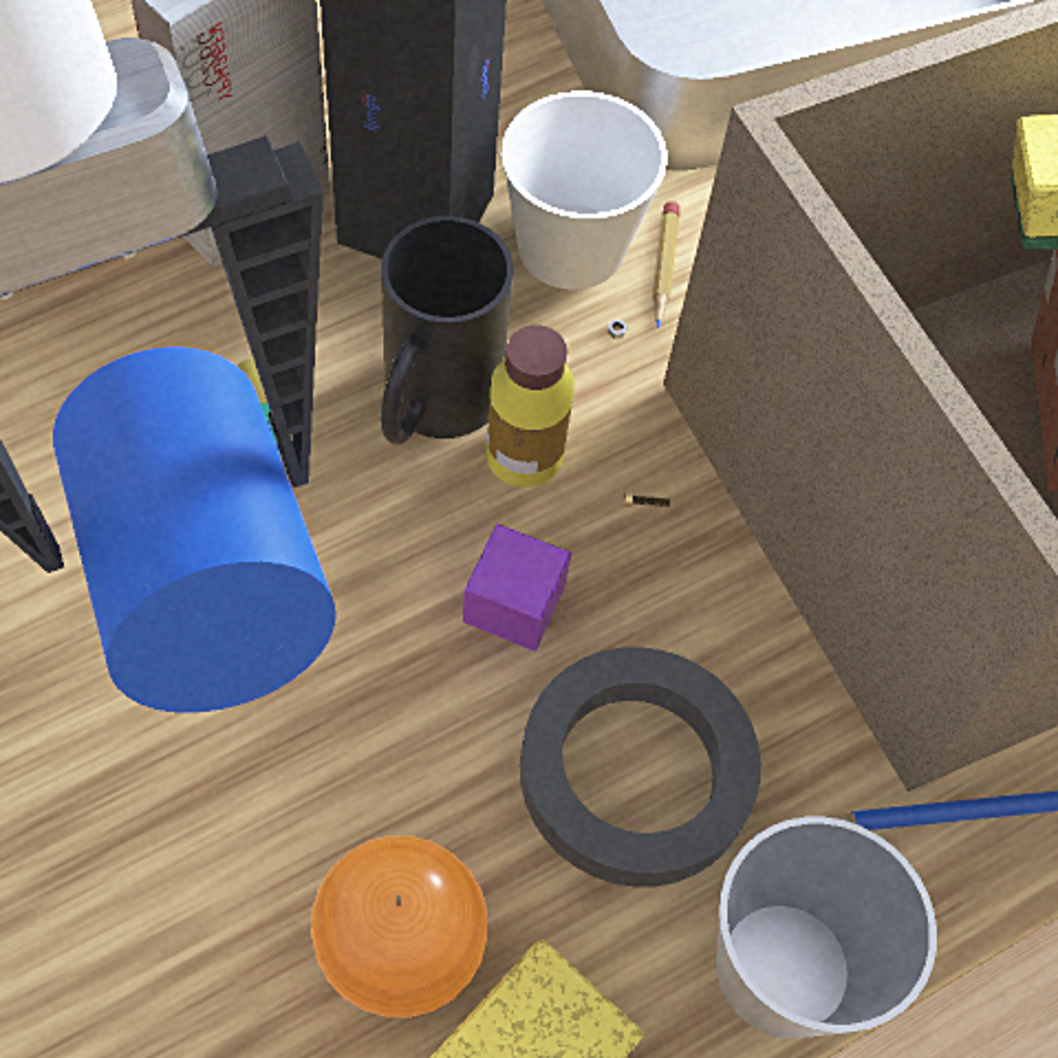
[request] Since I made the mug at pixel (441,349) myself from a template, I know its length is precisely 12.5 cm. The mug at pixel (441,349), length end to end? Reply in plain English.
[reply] The answer is 12.5 cm.
